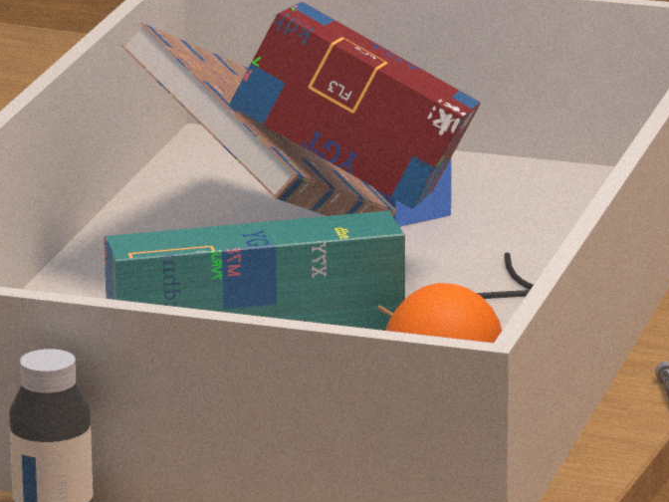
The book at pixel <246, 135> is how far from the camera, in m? 2.44 metres or so.
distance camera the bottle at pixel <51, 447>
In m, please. Estimated at 2.19 metres.
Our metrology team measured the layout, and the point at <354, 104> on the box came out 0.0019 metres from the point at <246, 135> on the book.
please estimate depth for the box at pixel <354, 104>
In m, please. Approximately 2.44 metres.
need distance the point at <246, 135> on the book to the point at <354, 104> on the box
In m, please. About 0.07 metres, going by the photo. Is 0.0019 metres a typo?
